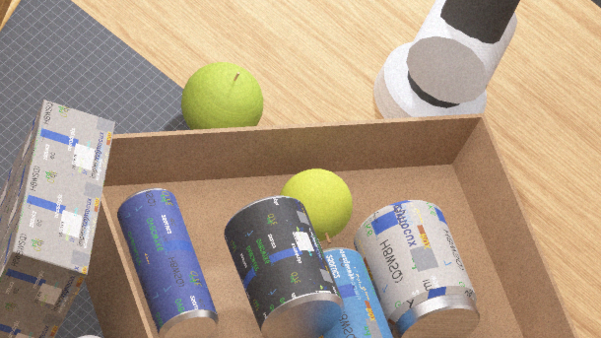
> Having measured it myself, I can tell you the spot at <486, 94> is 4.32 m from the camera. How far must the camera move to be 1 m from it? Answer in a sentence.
Going by the figure you gave, it's 3.32 m.
